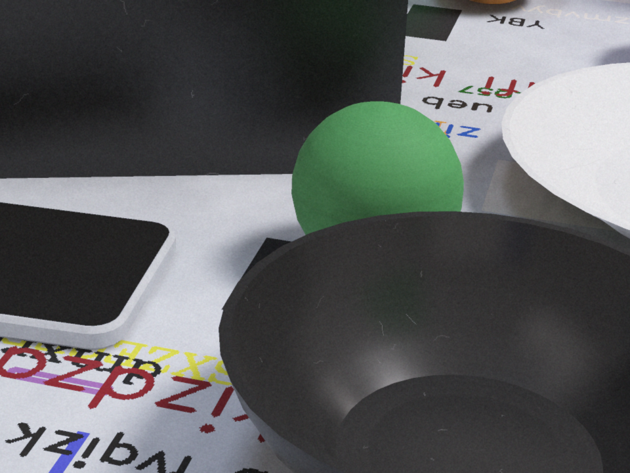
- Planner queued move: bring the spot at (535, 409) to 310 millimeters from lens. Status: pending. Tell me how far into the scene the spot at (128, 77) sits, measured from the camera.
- 468 millimeters
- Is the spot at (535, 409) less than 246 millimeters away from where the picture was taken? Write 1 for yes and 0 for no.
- 0
